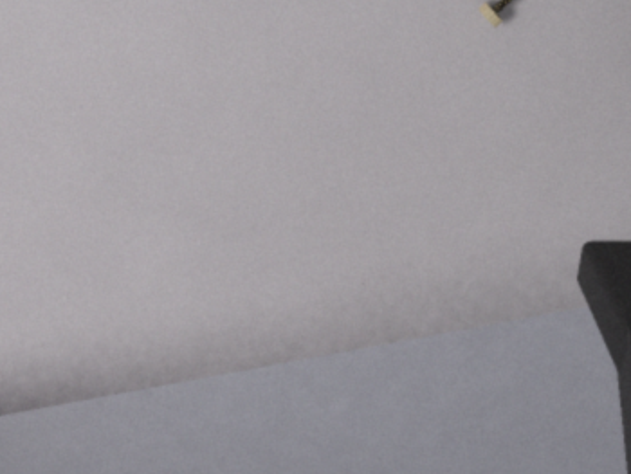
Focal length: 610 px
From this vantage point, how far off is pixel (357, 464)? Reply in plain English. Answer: 160.3 cm, roughly.
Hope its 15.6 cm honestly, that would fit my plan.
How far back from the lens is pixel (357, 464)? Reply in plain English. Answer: It's 160.3 cm away.
